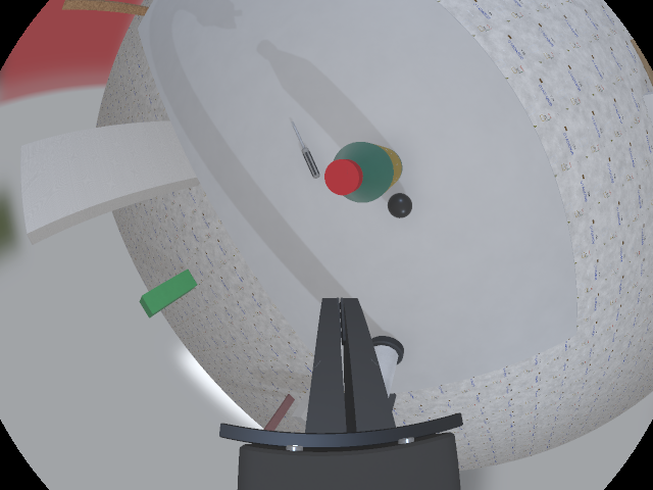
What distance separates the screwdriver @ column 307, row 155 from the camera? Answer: ~38.2cm
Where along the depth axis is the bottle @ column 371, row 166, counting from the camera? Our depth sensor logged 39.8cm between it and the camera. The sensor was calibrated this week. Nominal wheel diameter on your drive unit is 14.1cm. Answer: 39.8cm
